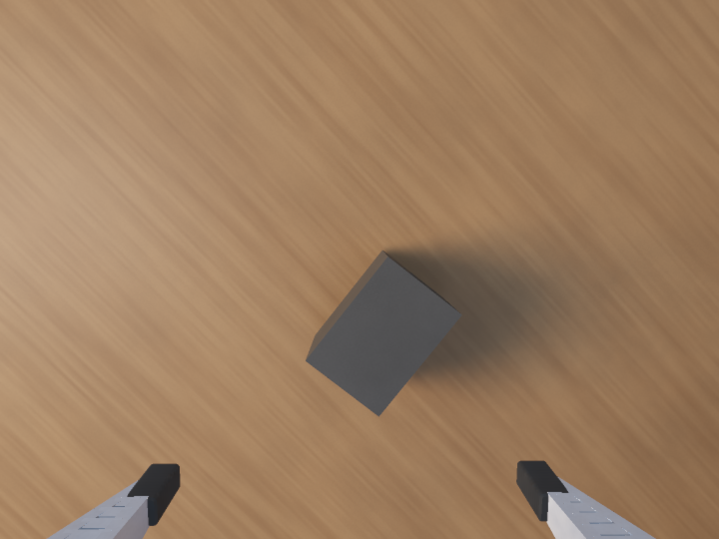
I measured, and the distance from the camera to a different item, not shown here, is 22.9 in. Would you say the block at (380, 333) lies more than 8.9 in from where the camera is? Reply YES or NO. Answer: NO
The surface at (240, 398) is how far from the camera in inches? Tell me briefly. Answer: I'd estimate 9.3 in.
